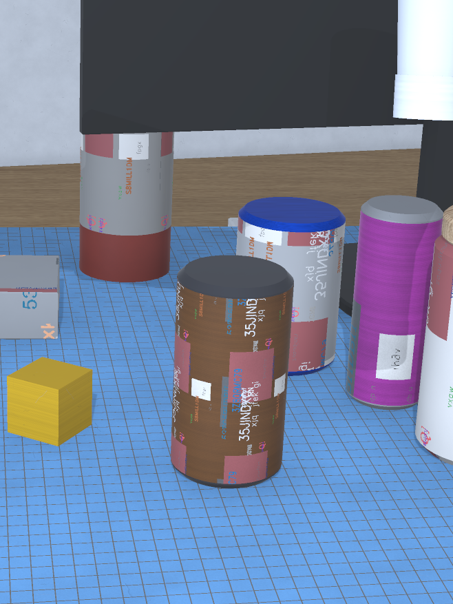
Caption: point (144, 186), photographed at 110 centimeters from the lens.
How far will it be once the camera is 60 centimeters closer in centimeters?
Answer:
It works out to 50 centimeters.
